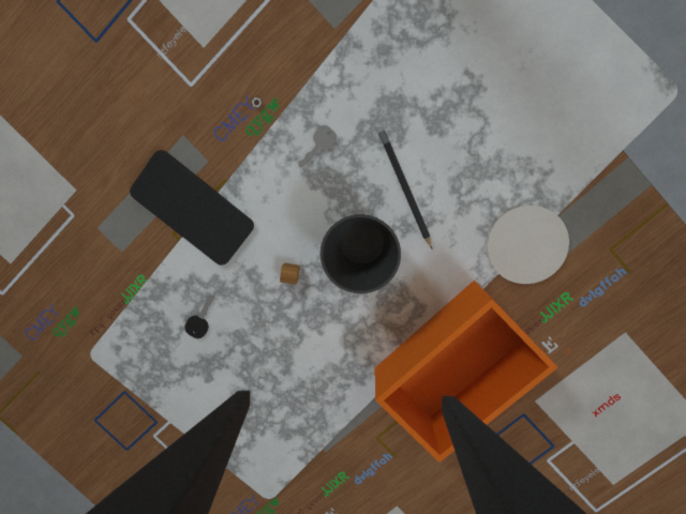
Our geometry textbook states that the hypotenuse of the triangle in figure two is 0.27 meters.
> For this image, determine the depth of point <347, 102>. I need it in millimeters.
494
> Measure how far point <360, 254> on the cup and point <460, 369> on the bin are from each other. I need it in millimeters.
187
